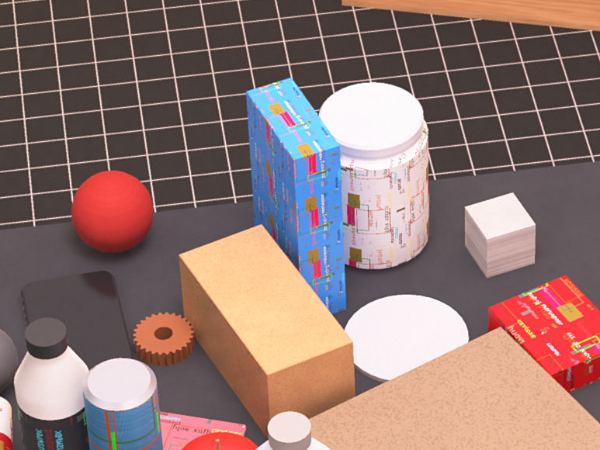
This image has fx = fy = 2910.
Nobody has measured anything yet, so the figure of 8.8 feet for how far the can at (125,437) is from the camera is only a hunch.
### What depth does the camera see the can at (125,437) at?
6.8 feet

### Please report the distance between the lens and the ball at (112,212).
7.6 feet

